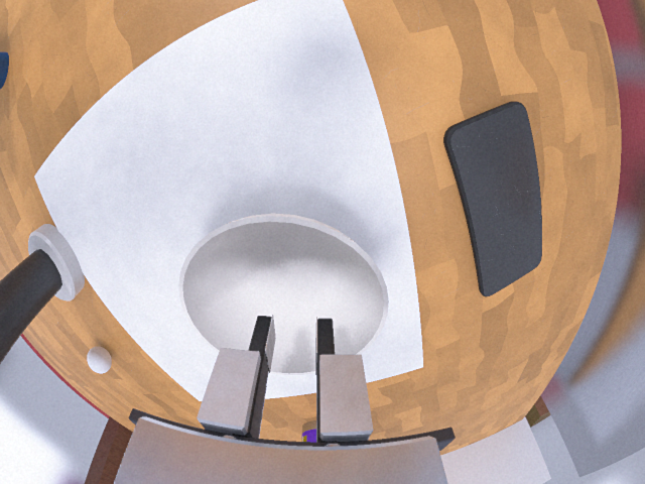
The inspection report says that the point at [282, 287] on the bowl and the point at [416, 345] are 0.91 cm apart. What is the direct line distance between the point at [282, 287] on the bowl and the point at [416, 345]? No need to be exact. 0.91 cm can't be right. It looks like about 15 cm.
